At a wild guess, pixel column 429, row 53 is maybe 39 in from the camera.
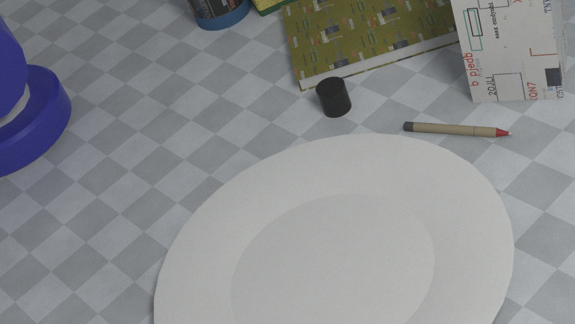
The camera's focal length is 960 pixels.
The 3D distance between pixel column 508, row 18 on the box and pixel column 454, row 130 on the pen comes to 4 in.
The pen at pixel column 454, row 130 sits 29 in from the camera.
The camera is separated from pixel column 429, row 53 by 33 in.
